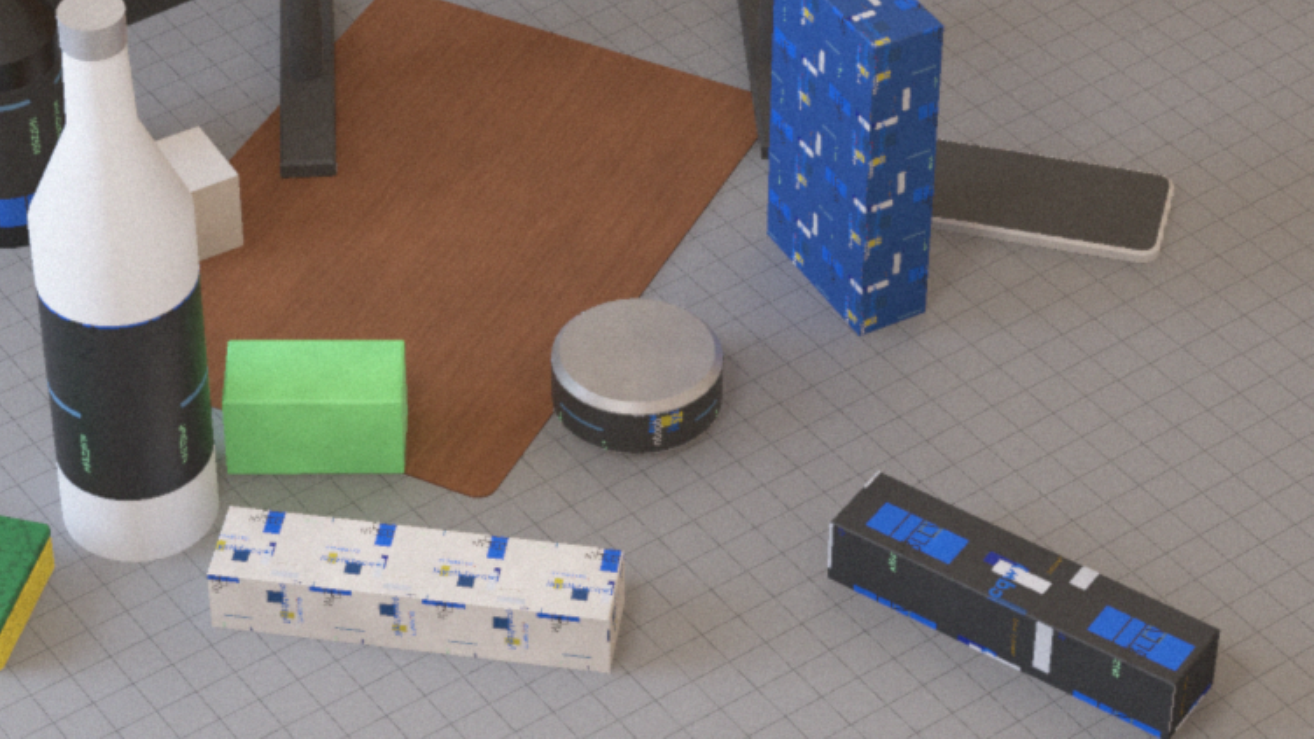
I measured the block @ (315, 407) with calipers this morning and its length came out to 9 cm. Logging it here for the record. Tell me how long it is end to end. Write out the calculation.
True size = 9.0 cm (given)
There's nothing to calculate: the length is 9.0 cm.
